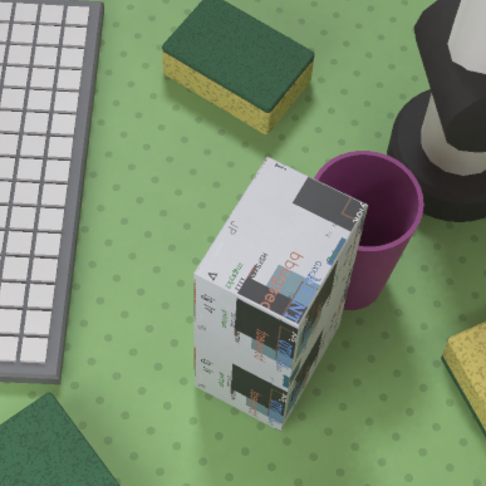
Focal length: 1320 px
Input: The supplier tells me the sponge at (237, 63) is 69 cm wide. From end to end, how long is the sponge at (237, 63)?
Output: Somewhere around 99mm.
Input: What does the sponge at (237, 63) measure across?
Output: It looks closer to 69mm, so I'd double-check that 69 cm.
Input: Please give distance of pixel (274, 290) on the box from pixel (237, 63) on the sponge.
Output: Estimated: 277mm.
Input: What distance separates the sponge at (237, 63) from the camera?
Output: 941mm.
